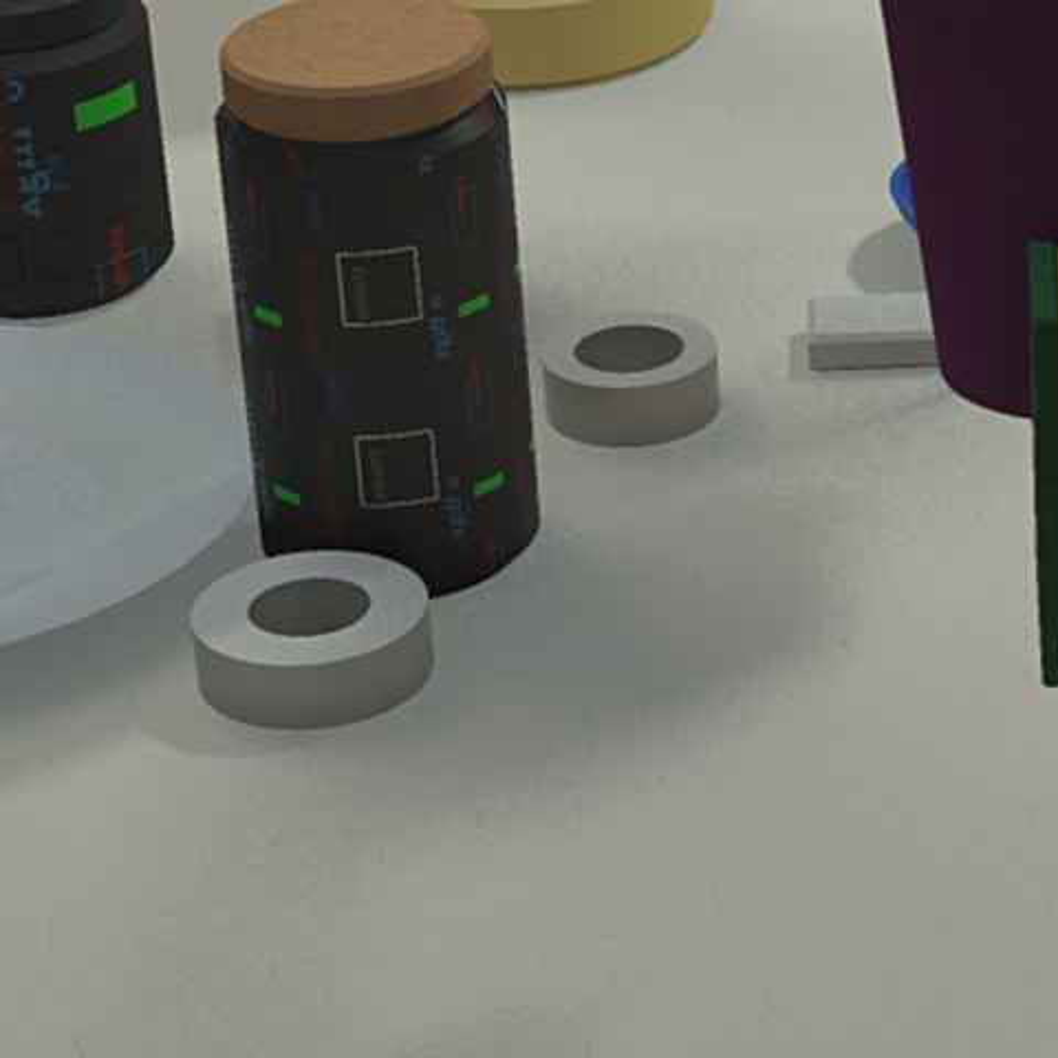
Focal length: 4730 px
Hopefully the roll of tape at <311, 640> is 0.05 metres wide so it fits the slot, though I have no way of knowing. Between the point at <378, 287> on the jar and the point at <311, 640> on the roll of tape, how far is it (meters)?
0.09 metres
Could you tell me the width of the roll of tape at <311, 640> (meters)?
0.06 metres
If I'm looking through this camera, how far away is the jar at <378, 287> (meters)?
1.22 metres
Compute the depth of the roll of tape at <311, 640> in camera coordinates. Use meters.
1.21 metres
